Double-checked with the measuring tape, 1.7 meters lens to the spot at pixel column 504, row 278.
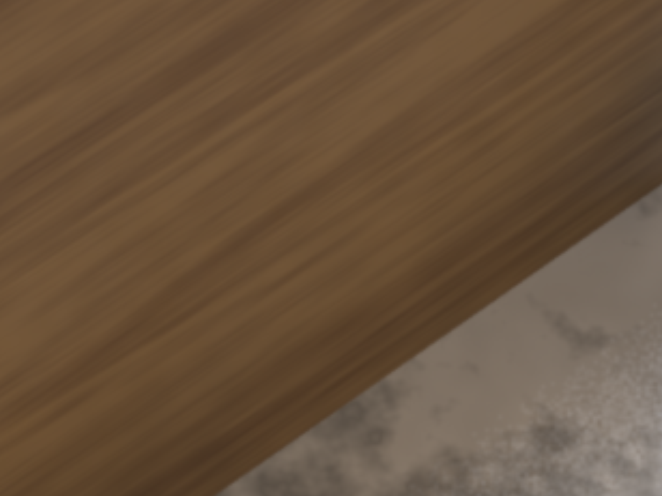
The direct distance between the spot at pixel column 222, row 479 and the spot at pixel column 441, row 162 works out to 0.2 meters.
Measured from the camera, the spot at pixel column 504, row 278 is 1.7 meters away.
